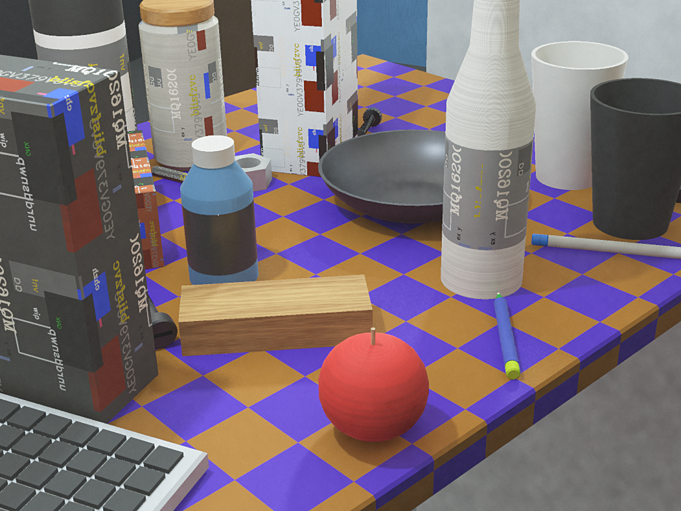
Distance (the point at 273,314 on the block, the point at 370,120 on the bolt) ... 39.8 cm
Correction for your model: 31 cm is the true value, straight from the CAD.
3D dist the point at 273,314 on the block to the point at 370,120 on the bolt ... 31 cm
